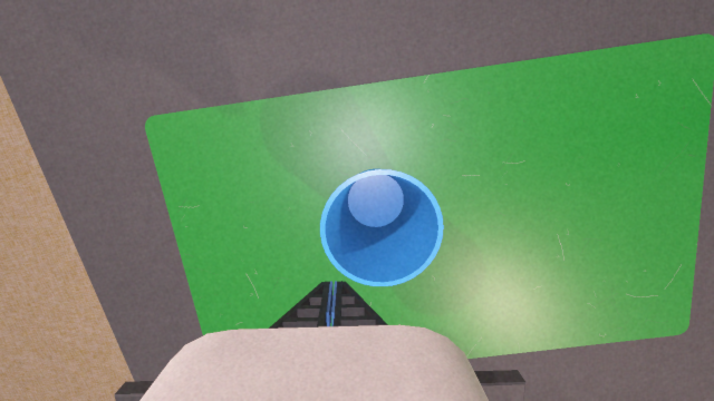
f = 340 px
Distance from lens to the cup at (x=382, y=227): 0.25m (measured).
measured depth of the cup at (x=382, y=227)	0.25m
